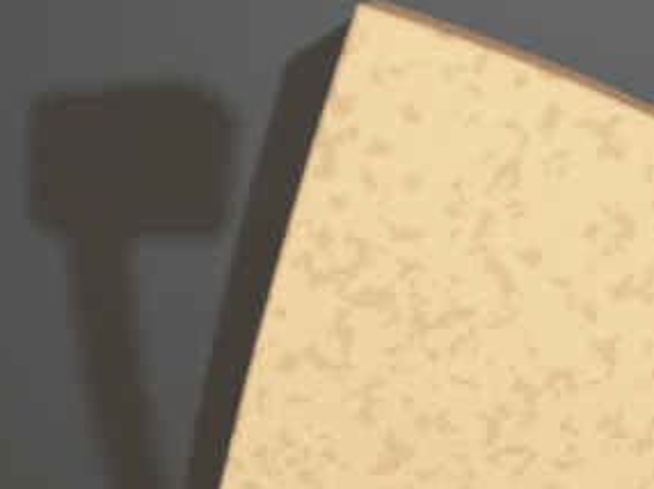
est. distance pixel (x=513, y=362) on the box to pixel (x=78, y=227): 14.1 centimetres
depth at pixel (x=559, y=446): 12.6 centimetres
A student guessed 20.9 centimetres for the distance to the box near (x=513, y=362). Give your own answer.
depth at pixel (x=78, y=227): 20 centimetres
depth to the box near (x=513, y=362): 12 centimetres
